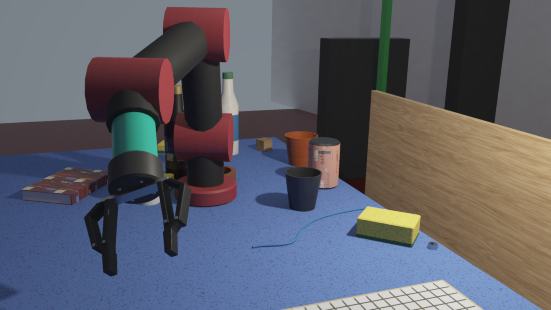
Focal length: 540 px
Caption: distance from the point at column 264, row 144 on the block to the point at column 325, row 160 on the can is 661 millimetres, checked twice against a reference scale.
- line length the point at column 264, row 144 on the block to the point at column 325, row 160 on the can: 661 millimetres
